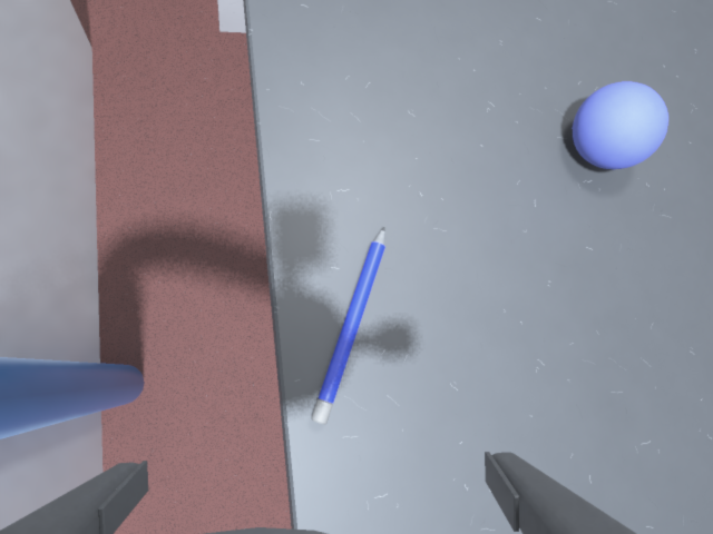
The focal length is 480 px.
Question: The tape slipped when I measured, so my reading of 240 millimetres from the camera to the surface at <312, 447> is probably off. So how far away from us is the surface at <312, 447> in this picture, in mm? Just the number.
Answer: 313

